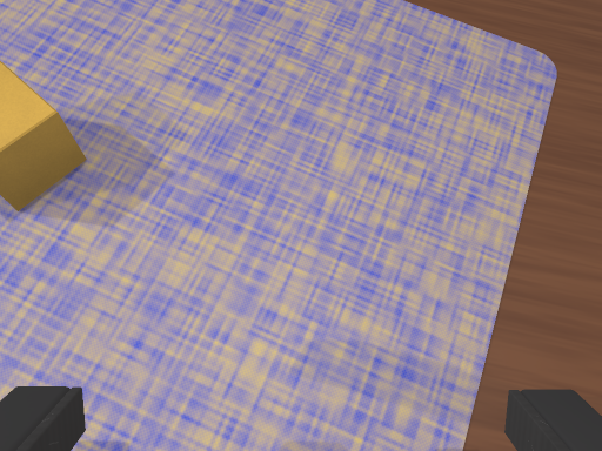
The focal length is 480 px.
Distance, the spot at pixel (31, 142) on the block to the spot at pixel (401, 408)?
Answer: ~16.4 centimetres.
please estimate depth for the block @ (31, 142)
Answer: ~17.2 centimetres.
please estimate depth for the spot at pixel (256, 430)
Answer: ~16.6 centimetres.
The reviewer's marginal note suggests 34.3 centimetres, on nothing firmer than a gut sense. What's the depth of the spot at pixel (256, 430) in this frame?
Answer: ~16.6 centimetres.
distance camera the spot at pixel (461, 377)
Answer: ~17.9 centimetres.
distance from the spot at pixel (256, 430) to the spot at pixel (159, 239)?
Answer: ~8.2 centimetres.
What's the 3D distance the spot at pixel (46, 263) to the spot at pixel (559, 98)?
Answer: ~24.6 centimetres.
